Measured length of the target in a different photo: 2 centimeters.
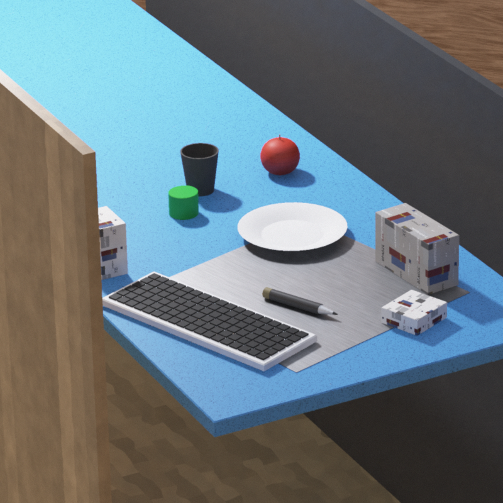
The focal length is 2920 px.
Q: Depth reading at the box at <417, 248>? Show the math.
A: Real size ≈ 16.8 cm
Opposite edges: (375, 223), (458, 274)
Apparent size = √((458 − 375)² + (274 − 223)²) = 97 px
Distance = focal length × real size / apparent size = 2920 × 16.8 / 97 = 505.7 cm
